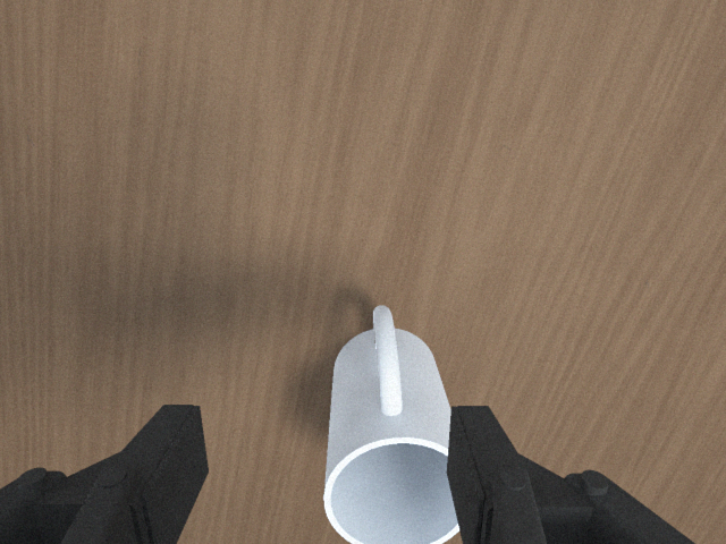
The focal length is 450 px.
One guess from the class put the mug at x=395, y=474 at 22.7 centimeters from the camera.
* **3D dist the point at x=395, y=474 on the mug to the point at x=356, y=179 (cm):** 17.3
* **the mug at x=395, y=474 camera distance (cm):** 26.2
